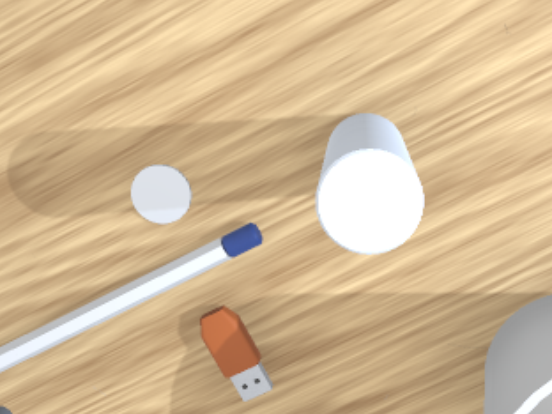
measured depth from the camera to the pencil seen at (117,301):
27.8 centimetres
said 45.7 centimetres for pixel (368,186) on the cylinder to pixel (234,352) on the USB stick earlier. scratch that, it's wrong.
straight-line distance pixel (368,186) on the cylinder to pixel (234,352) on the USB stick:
11.4 centimetres
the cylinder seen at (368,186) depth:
18.7 centimetres
